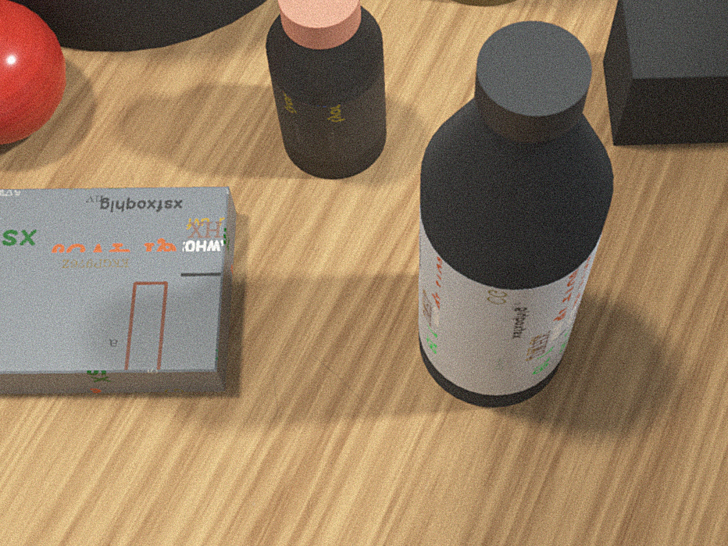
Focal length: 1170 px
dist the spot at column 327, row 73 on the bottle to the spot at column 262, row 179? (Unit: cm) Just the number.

8.1

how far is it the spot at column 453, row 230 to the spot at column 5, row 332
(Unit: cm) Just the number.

20.1

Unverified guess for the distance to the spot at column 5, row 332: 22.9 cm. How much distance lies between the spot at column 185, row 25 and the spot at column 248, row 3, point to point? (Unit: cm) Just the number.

3.1

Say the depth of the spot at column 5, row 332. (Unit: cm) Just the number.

45.3

